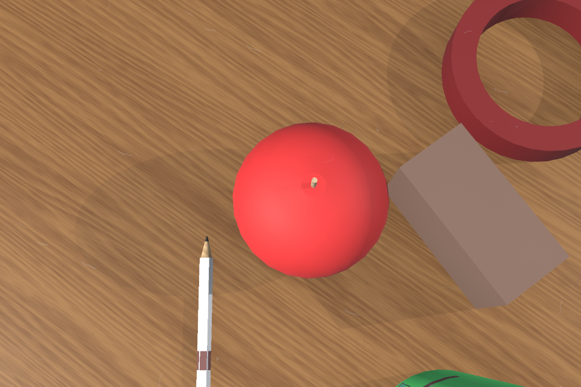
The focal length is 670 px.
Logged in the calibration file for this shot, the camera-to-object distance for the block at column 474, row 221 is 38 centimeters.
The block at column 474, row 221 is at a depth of 38 centimeters.
